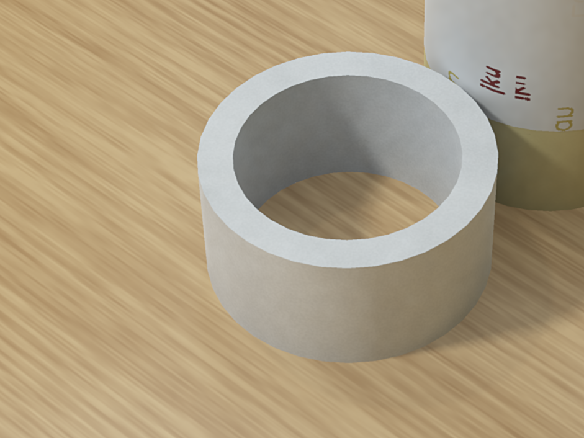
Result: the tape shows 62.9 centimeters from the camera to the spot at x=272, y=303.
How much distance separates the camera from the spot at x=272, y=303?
62.9 centimeters
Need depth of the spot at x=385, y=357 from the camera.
About 64 centimeters
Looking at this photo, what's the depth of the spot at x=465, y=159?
About 63.5 centimeters
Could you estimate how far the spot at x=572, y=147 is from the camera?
About 65.9 centimeters
